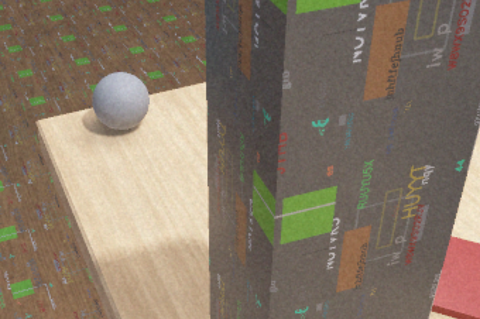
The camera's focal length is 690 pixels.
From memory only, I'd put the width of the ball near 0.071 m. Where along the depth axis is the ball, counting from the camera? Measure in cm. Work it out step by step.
Actual span: about 3.8 cm
Opposite edges: (100, 81), (140, 121)
Apparent span = sqrt((140 - 100)^2 + (121 - 81)^2) = 57 px
Depth = focal length * actual span / apparent span = 690 * 3.8 / 57 = 46.0 cm
